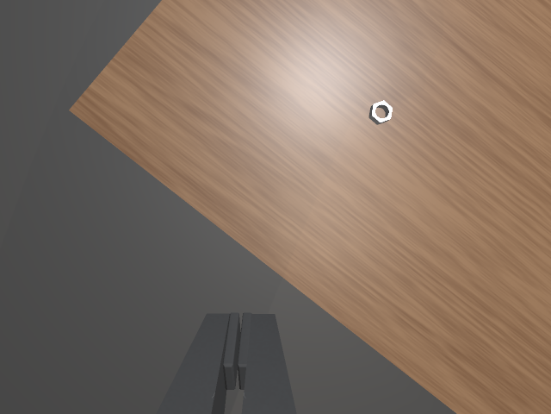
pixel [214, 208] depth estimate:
19 cm
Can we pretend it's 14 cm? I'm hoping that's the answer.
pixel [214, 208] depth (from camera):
19 cm
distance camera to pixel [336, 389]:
19 cm
